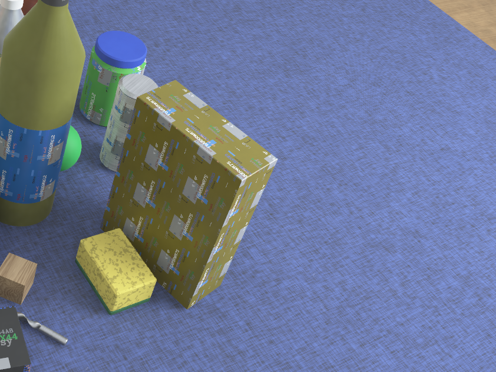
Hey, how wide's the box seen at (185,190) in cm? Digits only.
16.2
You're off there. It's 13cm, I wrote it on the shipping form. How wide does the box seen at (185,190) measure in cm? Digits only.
13
